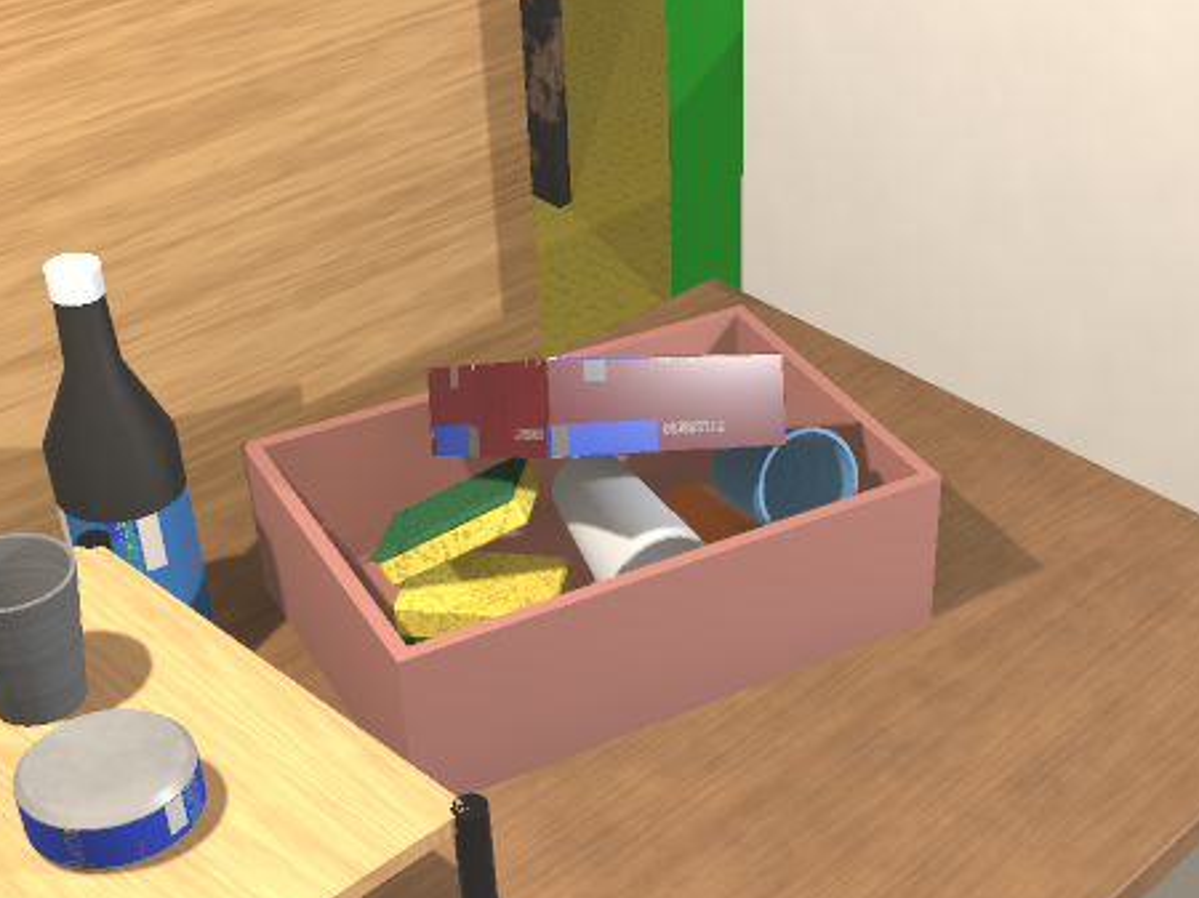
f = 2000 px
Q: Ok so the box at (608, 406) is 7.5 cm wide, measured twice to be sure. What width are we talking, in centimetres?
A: 7.5 cm
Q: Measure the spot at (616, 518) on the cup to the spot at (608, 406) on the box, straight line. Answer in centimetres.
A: 13.7 cm
